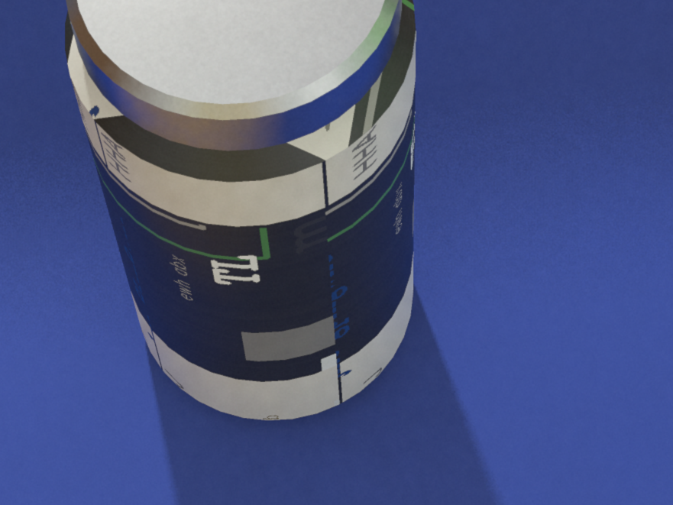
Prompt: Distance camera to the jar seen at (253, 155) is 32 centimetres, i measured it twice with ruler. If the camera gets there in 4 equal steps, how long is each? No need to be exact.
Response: 8 centimetres

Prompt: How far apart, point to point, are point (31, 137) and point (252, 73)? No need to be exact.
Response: 15 centimetres

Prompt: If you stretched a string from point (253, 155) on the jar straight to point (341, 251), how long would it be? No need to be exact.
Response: 4 centimetres

